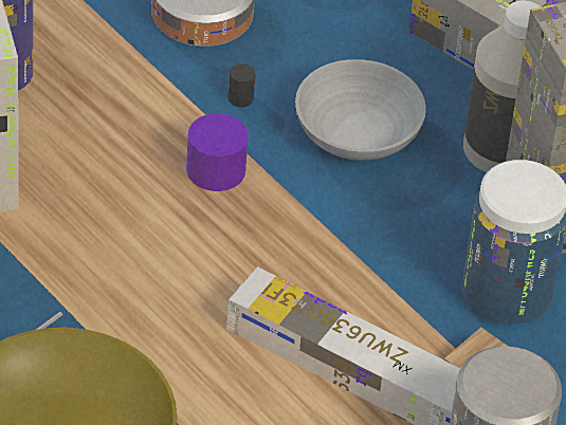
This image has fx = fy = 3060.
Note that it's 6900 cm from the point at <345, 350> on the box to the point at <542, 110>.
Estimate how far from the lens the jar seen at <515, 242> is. About 225 cm.
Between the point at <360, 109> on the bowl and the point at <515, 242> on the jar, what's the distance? About 26 cm.
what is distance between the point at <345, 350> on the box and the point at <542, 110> 6900 cm can't be right. It looks like about 23 cm.
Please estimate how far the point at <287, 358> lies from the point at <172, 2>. About 36 cm.
